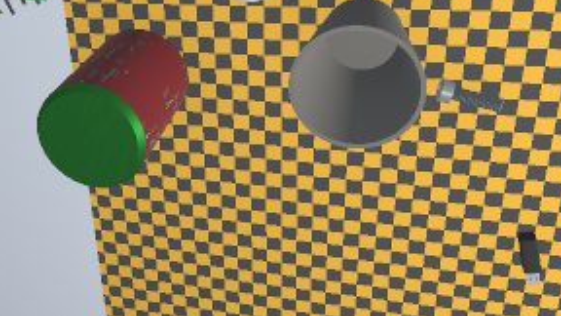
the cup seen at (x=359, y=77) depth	47.9 cm
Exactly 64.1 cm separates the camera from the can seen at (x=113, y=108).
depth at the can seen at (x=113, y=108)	64.1 cm
